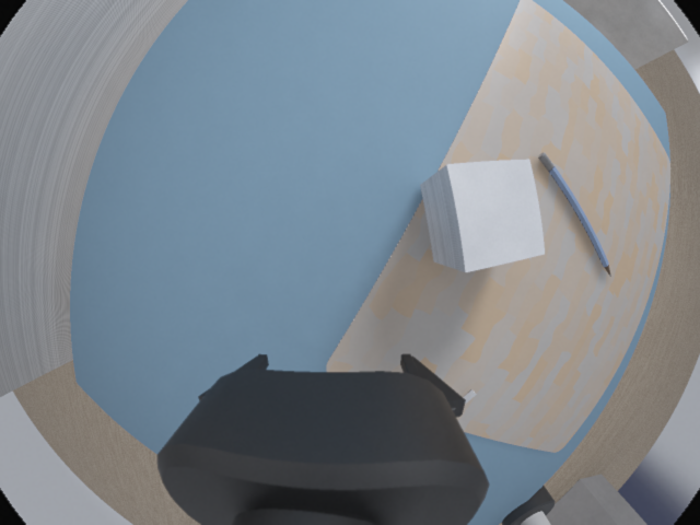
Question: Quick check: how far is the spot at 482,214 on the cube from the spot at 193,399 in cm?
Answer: 26.1 cm

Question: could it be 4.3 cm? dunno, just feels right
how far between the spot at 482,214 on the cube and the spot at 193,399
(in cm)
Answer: 26.1 cm

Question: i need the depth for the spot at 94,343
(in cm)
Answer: 18 cm

